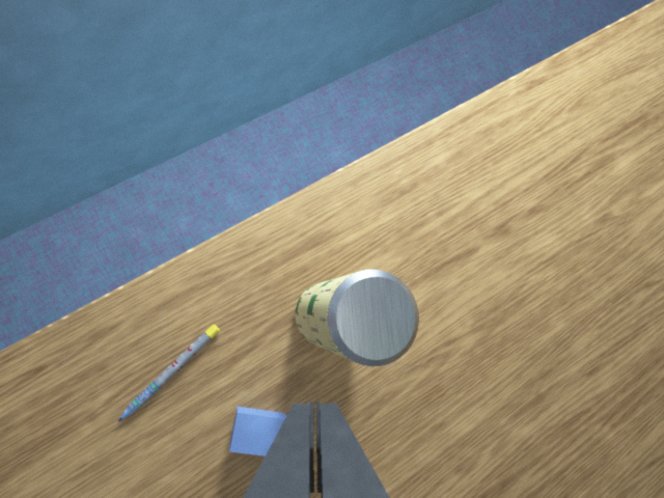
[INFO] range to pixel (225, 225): 112.7 cm.
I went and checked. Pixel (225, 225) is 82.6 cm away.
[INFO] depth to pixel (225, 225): 82.6 cm.
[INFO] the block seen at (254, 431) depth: 23.5 cm.
